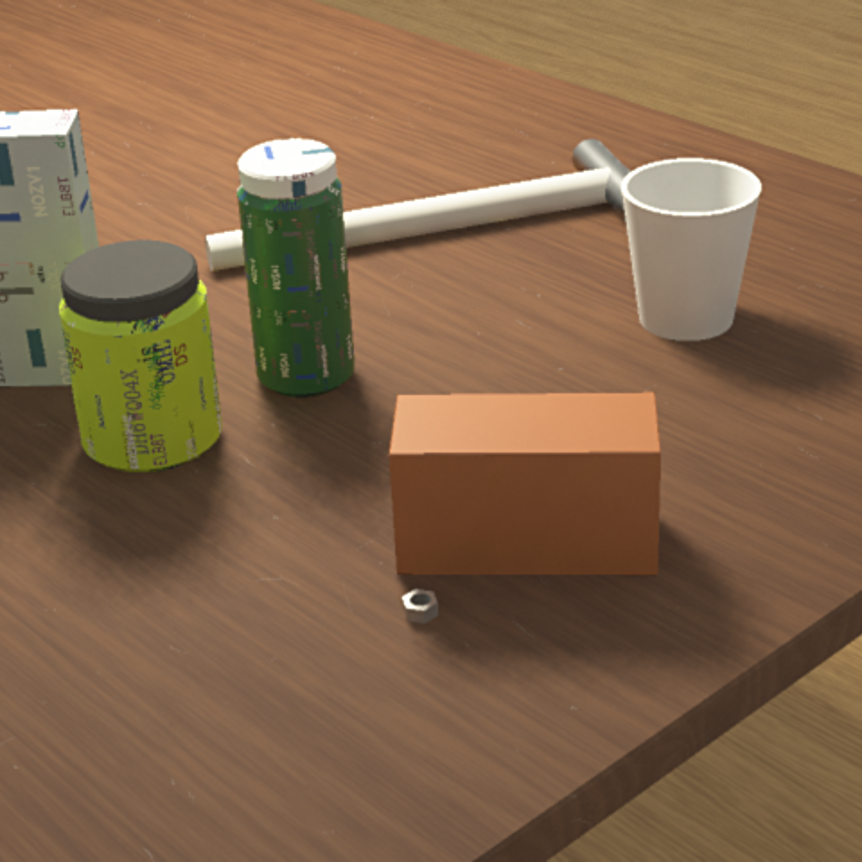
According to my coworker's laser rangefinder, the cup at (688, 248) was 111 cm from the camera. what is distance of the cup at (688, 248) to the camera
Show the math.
Distance ≈ 111.0 cm (as stated)
So the depth is 111.0 cm.
